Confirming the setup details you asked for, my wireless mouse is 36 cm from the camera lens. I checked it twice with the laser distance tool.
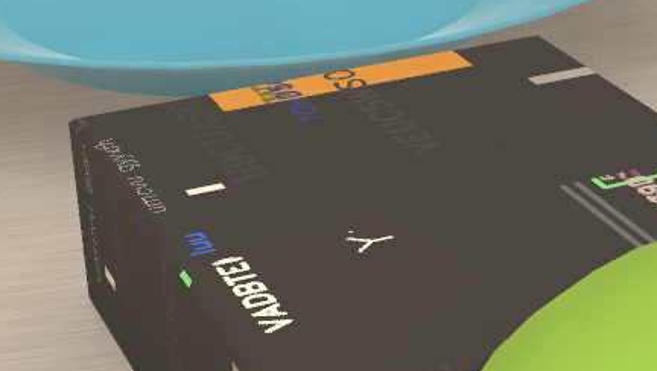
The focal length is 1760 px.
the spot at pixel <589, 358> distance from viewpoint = 12.7 cm
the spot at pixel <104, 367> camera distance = 24.3 cm
